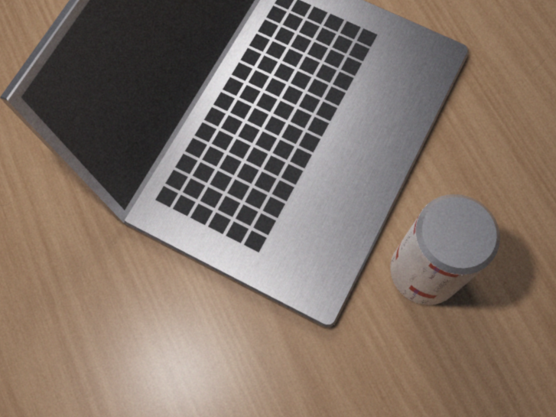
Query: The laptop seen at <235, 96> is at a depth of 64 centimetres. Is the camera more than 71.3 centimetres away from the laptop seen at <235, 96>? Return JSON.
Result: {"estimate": false}
